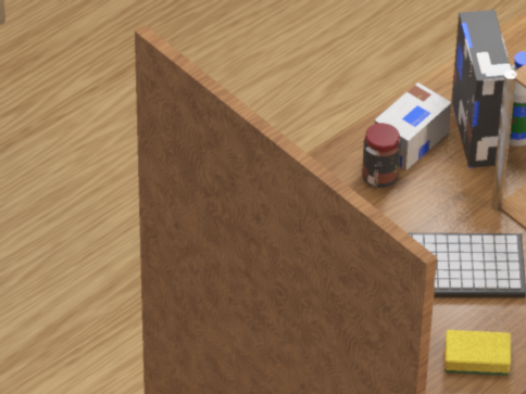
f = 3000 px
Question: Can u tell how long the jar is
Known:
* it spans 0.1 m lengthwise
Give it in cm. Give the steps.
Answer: Physical size ≈ 10.0 cm (from the question)
Answer: 10.0 cm
